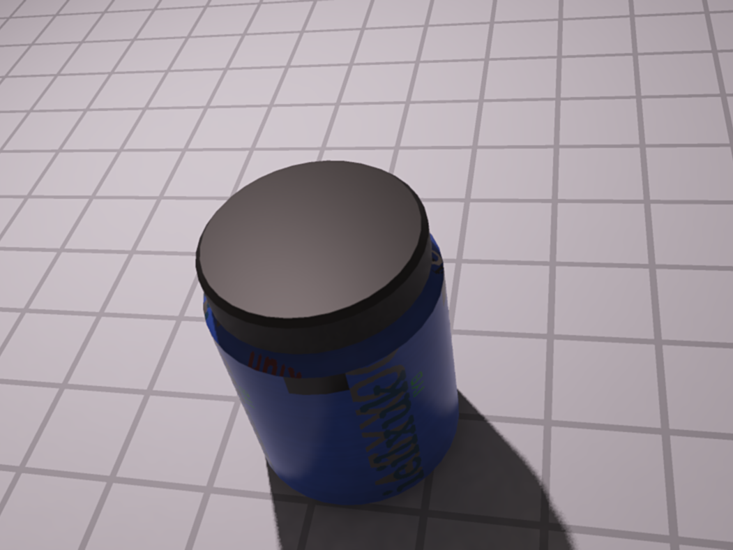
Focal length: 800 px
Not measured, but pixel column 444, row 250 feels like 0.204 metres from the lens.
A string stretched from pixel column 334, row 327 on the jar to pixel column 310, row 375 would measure 0.018 metres.
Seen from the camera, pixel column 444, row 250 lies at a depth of 0.359 metres.
